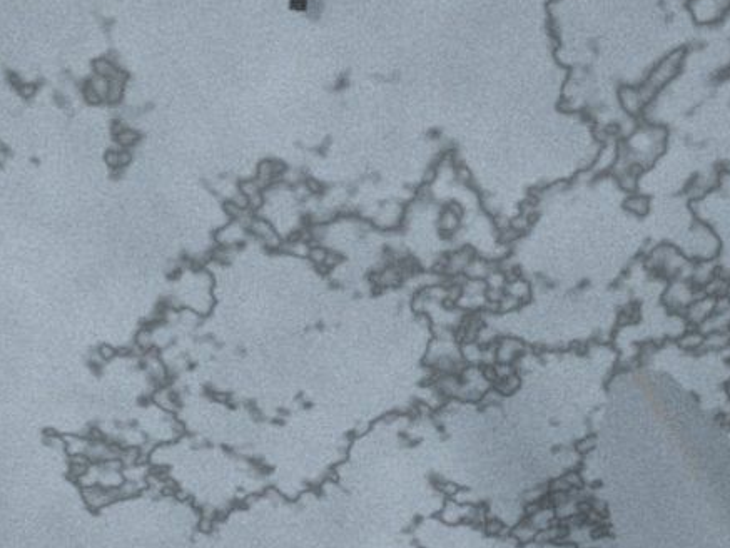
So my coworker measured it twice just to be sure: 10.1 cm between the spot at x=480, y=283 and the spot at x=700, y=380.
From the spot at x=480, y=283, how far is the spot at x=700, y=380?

10.1 cm

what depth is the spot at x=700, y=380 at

36.5 cm

